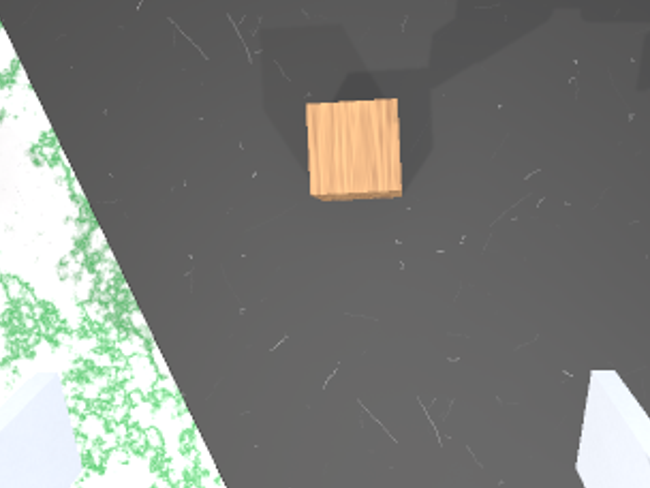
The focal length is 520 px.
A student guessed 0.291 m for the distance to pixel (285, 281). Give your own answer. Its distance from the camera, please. 0.319 m
